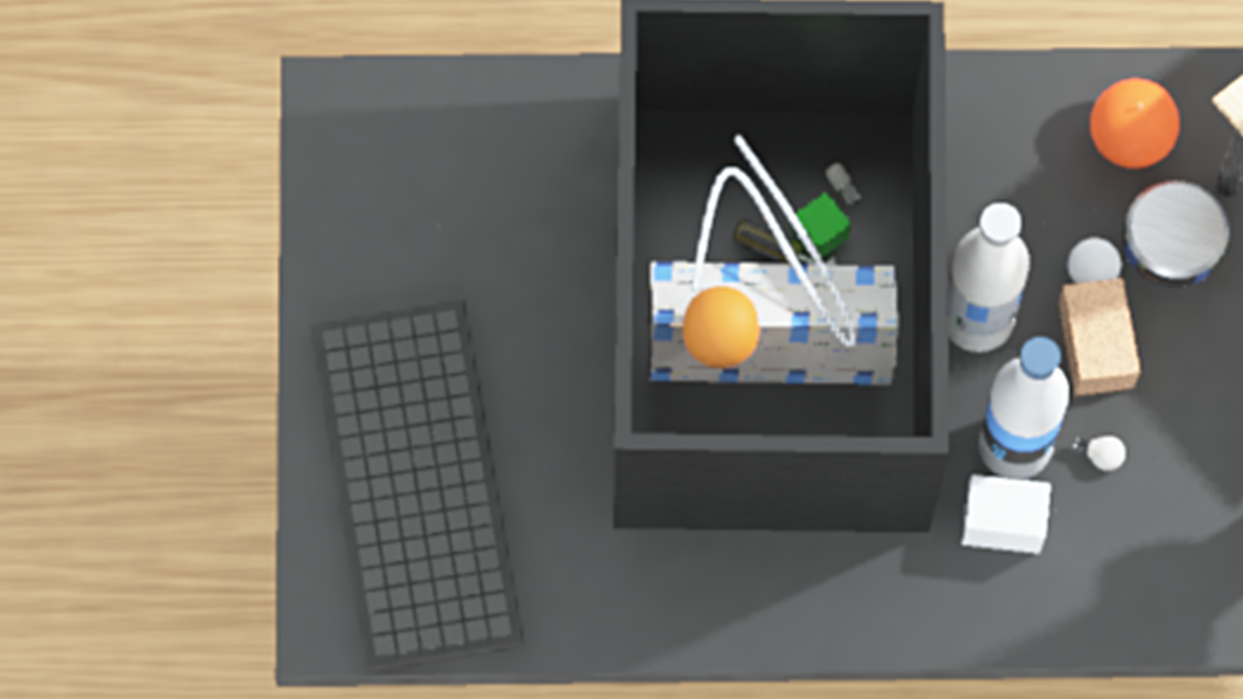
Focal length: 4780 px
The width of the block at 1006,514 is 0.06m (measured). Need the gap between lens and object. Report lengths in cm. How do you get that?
Physical size ~ 6.0 cm, as given
Endpoints: (968, 510), (1044, 518)
Size in pixels = sqrt((1044 - 968)**2 + (518 - 510)**2) = 76 px
Distance = focal length * physical size / size in pixels = 4780 * 6.0 / 76 = 377.4 cm
